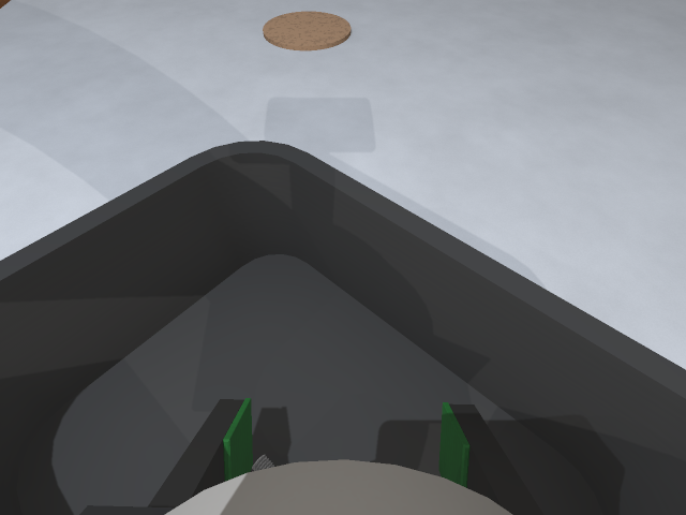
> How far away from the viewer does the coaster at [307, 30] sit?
35.5 cm
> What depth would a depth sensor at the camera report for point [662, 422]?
8.6 cm
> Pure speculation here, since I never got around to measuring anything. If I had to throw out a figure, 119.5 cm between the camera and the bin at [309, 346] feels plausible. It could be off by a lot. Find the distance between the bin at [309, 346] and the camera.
15.1 cm
